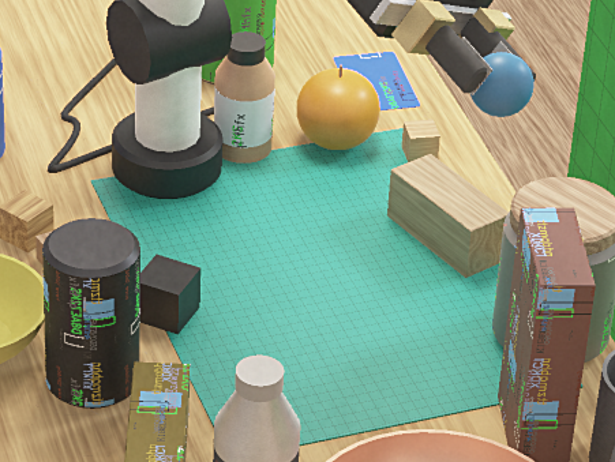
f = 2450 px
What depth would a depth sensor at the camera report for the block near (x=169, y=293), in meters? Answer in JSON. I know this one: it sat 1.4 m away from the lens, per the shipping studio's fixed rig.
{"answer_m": 1.4}
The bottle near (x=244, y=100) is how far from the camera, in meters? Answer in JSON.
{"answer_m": 1.53}
